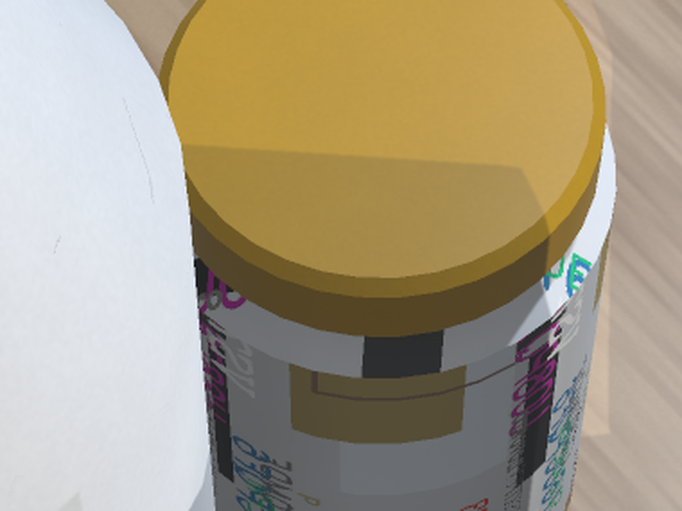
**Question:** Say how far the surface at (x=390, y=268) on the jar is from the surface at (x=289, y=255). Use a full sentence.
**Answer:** The straight-line distance between the surface at (x=390, y=268) on the jar and the surface at (x=289, y=255) is 1.4 centimetres.

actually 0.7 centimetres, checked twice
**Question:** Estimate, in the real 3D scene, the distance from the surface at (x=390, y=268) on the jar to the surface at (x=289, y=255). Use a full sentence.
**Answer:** Between the surface at (x=390, y=268) on the jar and the surface at (x=289, y=255), the distance is 0.7 centimetres.

